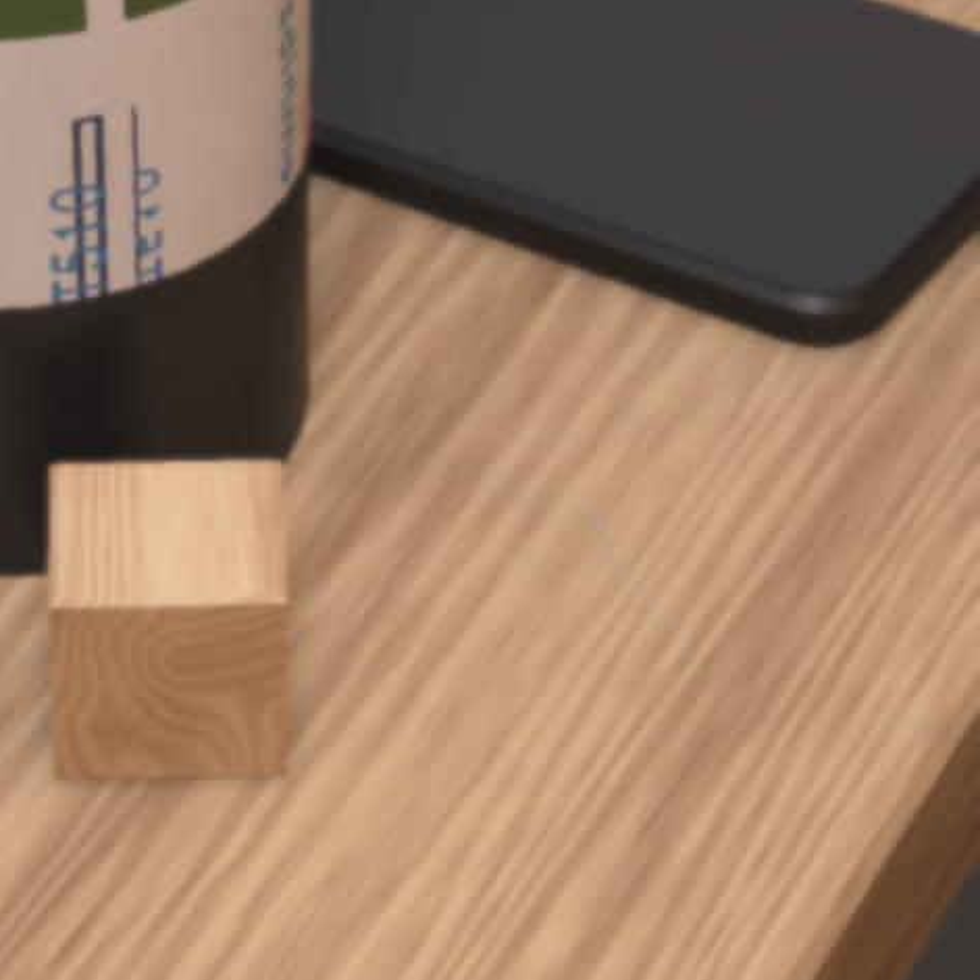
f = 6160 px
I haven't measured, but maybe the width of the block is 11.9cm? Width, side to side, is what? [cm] 2.7cm
